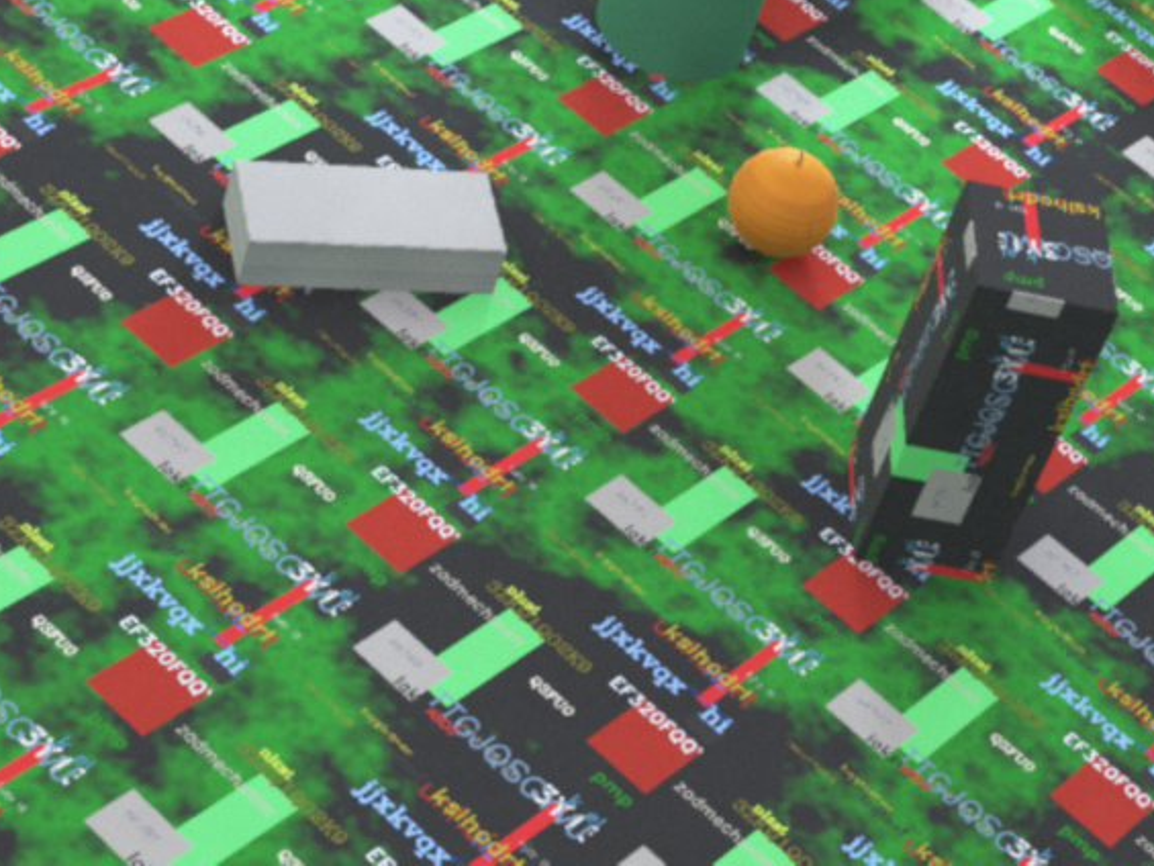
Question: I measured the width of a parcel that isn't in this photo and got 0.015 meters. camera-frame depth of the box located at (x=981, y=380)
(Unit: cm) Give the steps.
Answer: Actual size ≈ 9.7 cm
Opposite edges: (895, 347), (1066, 421)
Size in pixels = √((1066 − 895)² + (421 − 347)²) = 186 px
Focal length ≈ 3410 px
Depth = focal length × actual size ÷ size in pixels = 3410 × 9.7 ÷ 186 = 177.8 cm
